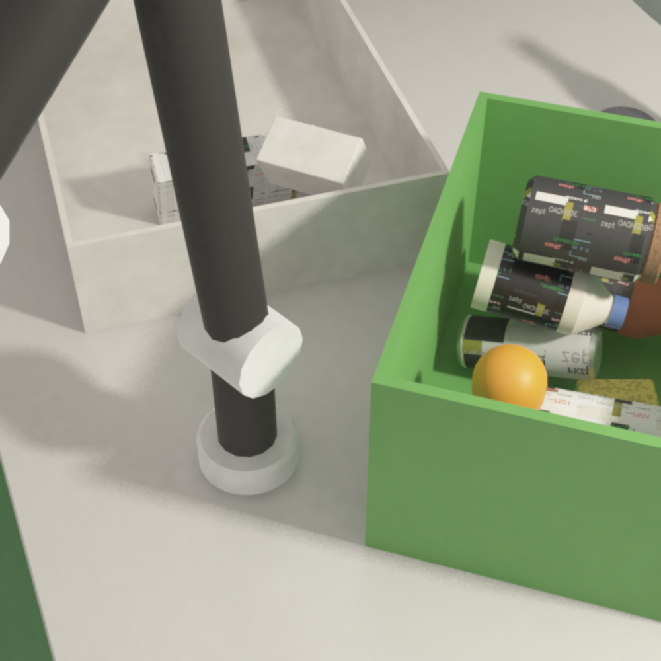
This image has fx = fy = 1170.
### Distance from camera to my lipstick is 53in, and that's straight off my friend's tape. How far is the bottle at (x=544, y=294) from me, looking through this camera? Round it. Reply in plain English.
Roughly 42in from the viewpoint.

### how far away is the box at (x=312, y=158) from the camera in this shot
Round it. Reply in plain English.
Around 48in.

